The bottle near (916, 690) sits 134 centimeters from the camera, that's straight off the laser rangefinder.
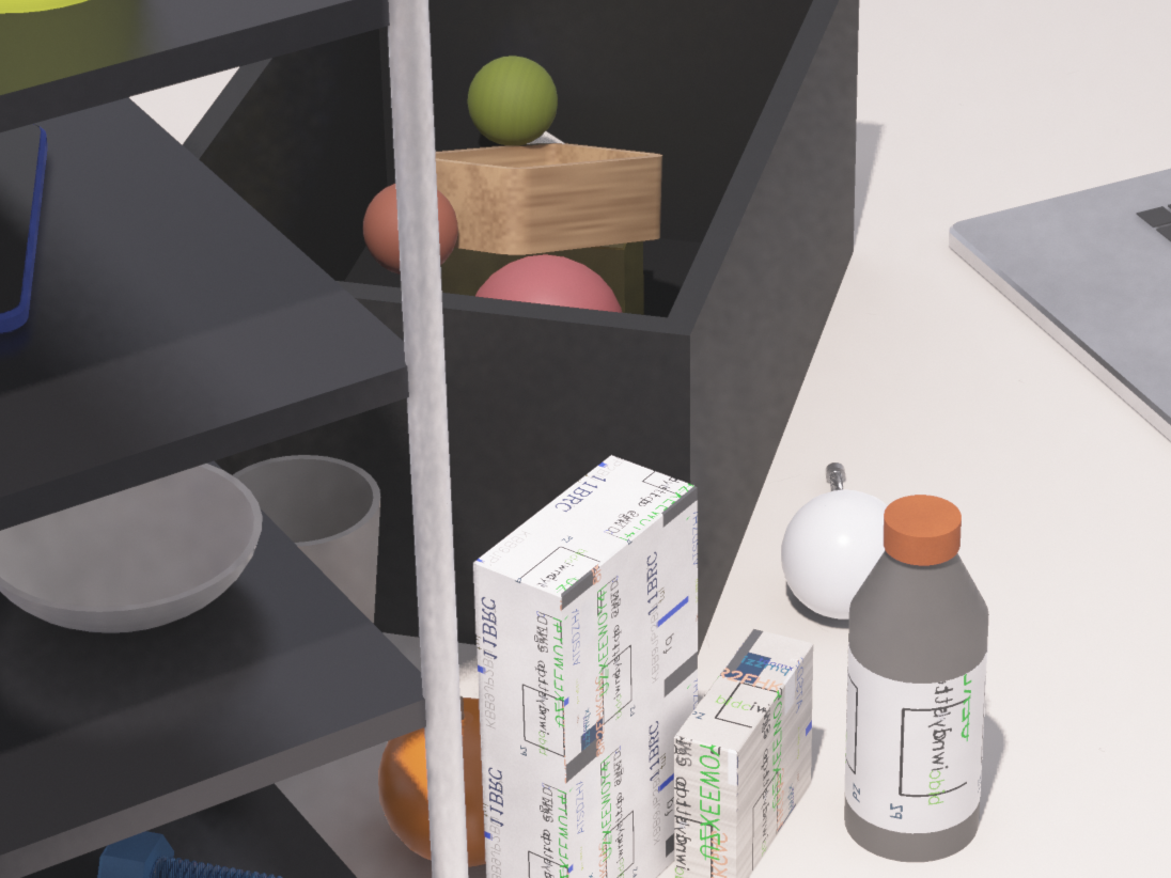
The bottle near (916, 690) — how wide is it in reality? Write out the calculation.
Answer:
Depth = 134.0 cm, as given
Endpoints: (847, 675), (985, 681)
Size in pixels = √((985 - 847)² + (681 - 675)²) = 138 px
Focal length ≈ 3610 px
Real size = depth · size in pixels / focal length = 134.0 · 138 / 3610 = 5.1 cm
